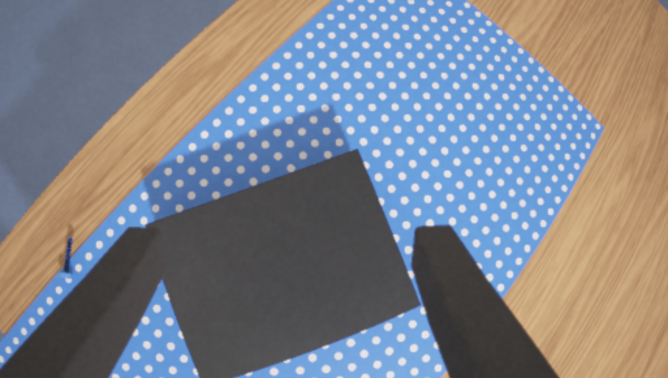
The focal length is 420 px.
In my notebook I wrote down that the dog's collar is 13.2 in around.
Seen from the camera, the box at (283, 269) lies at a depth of 10.2 in.
